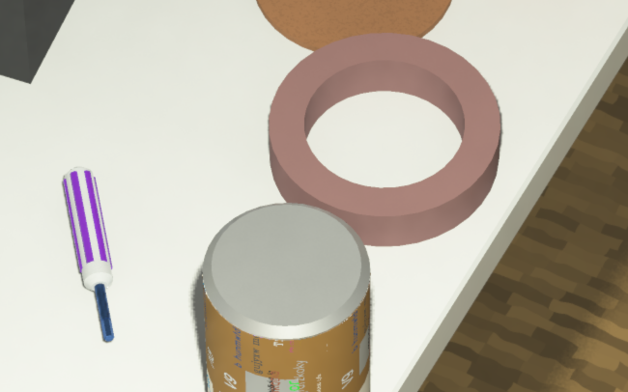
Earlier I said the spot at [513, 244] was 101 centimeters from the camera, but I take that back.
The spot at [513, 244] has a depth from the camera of 332 centimeters.
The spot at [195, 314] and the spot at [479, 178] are 15 centimeters apart.
